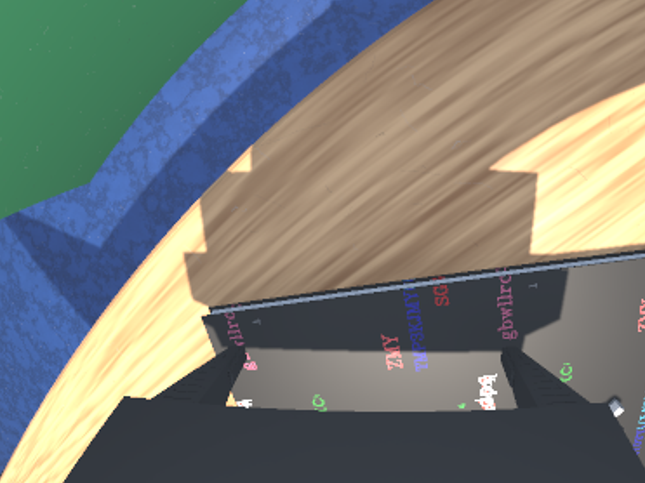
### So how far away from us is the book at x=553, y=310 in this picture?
~148 millimeters

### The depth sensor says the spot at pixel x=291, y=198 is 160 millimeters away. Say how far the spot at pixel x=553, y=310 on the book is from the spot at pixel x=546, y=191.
~46 millimeters

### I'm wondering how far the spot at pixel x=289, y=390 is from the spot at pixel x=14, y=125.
~582 millimeters

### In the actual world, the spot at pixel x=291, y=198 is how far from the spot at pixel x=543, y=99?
~98 millimeters

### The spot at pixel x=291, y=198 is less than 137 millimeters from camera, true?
no

